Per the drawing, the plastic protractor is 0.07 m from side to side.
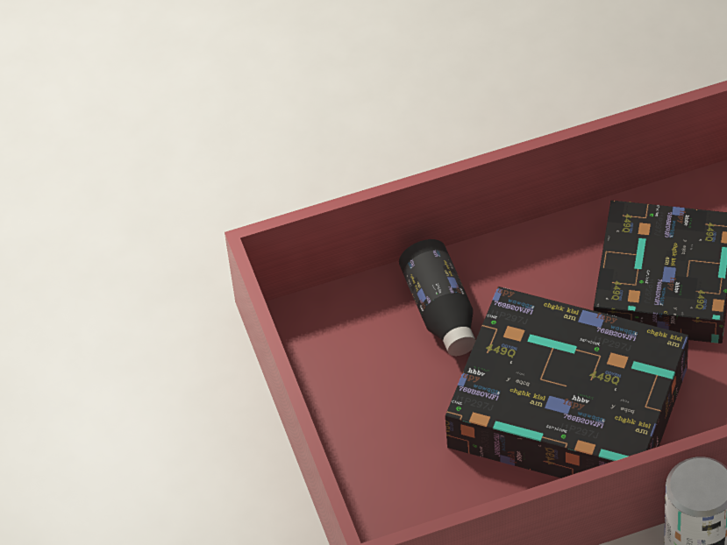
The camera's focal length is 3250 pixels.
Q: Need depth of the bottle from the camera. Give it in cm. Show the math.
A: Physical size ≈ 5.0 cm
Endpoints: (417, 308), (463, 288)
Size in the image = sqrt((463 - 417)^2 + (308 - 288)^2) = 50 px
Distance from the camera = focal length * physical size / size in the image = 3250 * 5.0 / 50 = 325.0 cm
